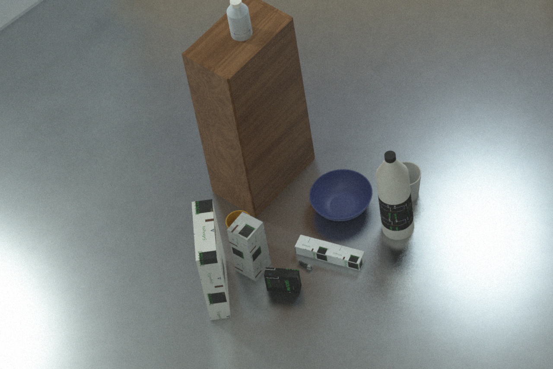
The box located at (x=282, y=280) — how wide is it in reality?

Around 0.1 m, I'd say.

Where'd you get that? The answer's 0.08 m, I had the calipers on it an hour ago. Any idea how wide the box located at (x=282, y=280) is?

0.08 m wide.

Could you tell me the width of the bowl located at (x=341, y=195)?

0.14 m

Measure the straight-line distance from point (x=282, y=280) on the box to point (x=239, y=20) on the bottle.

0.58 m

